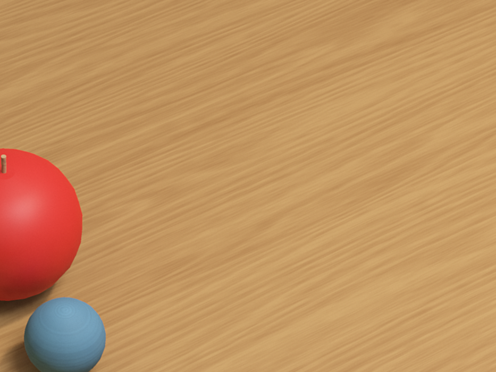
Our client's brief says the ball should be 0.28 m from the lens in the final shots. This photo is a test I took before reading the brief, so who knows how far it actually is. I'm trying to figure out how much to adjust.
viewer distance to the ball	0.973 m
